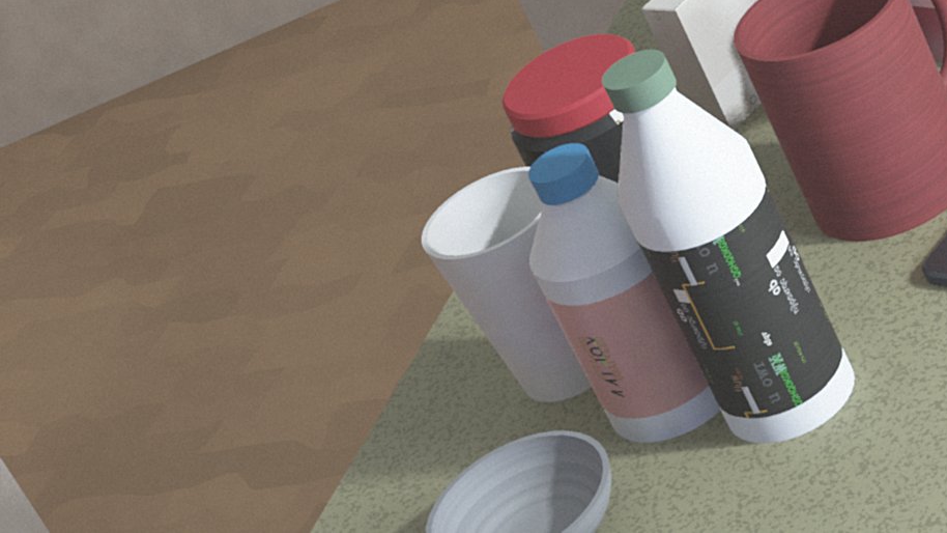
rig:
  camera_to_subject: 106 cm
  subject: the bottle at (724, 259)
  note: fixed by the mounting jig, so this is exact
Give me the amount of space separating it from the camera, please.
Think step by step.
Depth = 106.0 cm (given)
Answer: 106.0 cm
